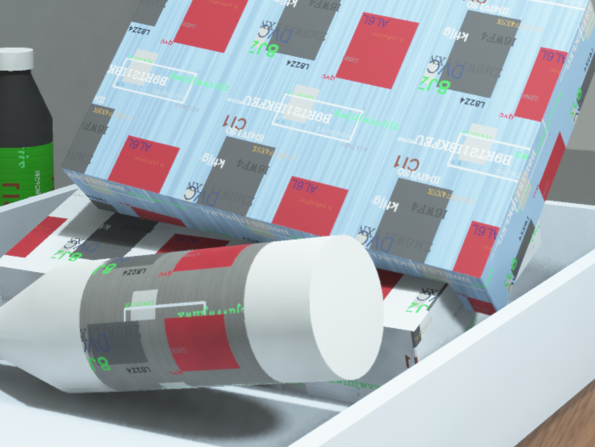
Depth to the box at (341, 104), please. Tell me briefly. 40.6 in, roughly.
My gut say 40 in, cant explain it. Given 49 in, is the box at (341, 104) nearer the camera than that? yes
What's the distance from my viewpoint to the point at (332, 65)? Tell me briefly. It's roughly 41.2 in from the lens.
